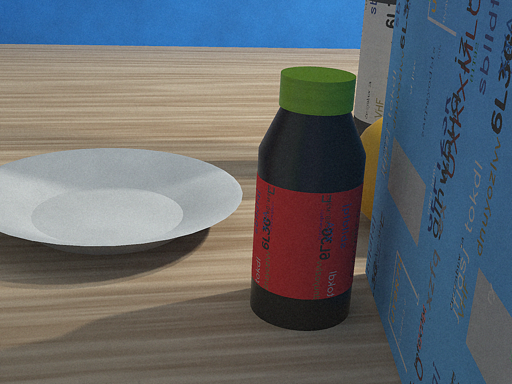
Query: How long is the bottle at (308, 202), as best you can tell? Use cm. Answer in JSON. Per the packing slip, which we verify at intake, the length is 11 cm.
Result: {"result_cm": 11}
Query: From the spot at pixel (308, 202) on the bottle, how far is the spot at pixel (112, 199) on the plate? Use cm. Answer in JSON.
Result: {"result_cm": 17.2}
